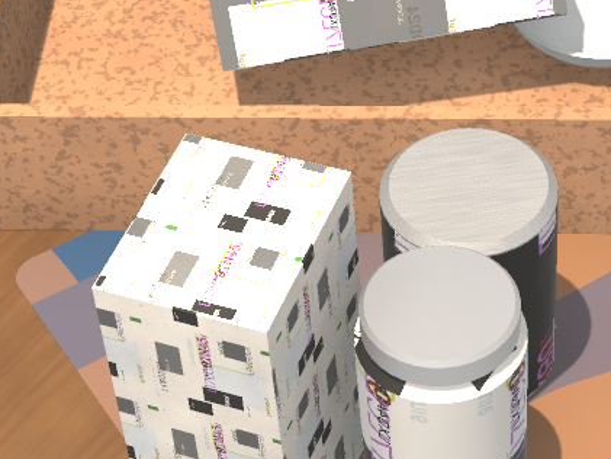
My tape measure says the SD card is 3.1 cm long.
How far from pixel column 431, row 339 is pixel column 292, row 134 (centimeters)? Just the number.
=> 18.9
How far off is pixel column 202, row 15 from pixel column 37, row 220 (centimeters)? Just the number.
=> 16.4
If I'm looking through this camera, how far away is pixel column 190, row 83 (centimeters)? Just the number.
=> 108.2
